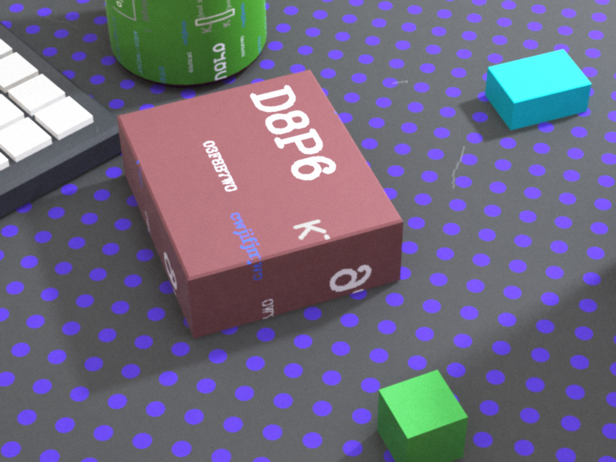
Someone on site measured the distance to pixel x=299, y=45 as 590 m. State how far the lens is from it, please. 590 m can't be right. It looks like about 589 millimetres.
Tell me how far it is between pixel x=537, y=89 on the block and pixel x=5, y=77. About 211 millimetres apart.
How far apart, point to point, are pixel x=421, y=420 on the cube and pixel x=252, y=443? They're about 57 millimetres apart.
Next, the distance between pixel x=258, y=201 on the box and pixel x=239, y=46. Somewhere around 107 millimetres.
